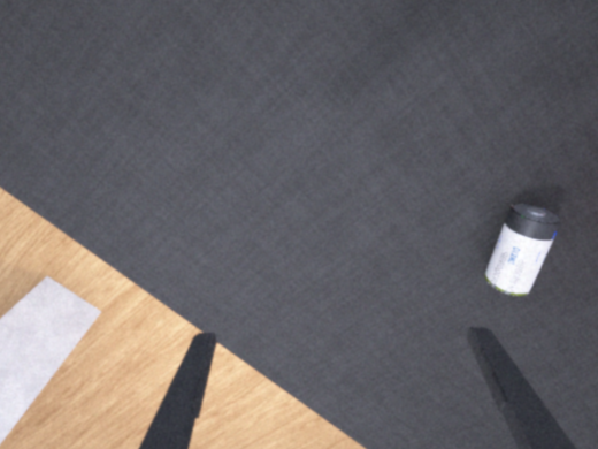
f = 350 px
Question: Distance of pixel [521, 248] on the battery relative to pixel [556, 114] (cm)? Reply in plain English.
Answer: The distance is about 7.5 cm.

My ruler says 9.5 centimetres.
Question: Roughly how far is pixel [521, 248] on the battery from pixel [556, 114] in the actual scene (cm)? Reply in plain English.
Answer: It comes to 9.5 cm.

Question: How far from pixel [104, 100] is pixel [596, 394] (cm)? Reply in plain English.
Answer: Straight line: 52.7 cm.

